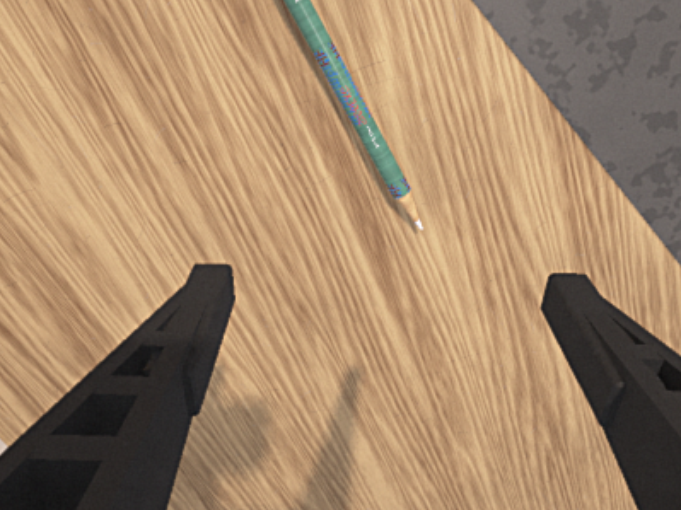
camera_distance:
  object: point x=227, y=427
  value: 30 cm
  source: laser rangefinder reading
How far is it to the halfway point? 15 cm
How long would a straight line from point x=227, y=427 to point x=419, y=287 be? 13.9 cm
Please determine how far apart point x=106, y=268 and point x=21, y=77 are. 8.9 cm
